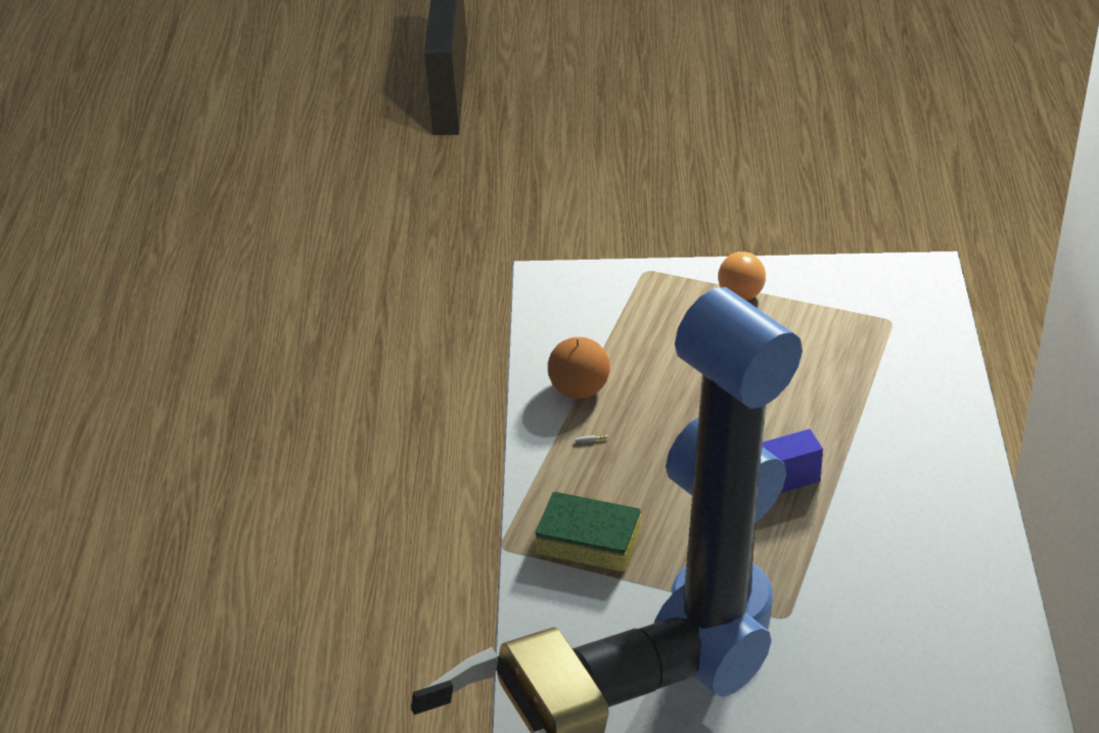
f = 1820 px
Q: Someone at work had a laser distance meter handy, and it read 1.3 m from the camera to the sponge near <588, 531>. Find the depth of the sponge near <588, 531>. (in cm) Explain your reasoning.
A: Depth ≈ 130.0 cm, as given
Answer: 130.0 cm
